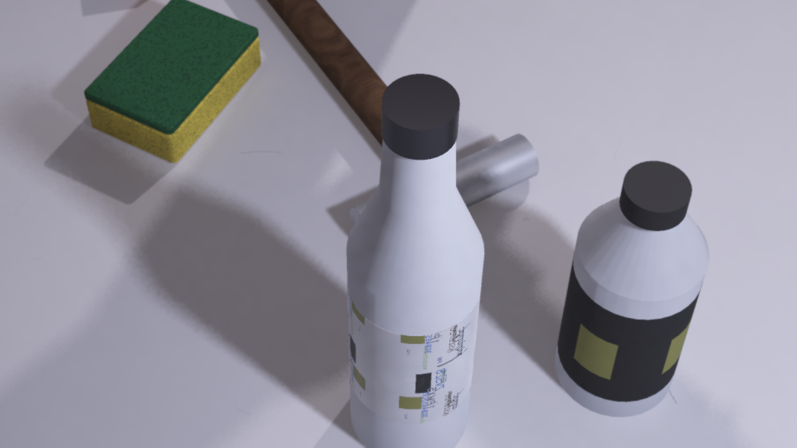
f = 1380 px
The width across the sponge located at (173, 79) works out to 0.07 metres.
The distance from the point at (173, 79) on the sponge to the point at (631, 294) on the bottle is 0.322 metres.
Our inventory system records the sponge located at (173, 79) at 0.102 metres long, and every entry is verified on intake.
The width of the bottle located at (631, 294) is 0.059 metres.
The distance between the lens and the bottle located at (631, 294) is 0.622 metres.
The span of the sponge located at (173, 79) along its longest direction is 0.102 metres.
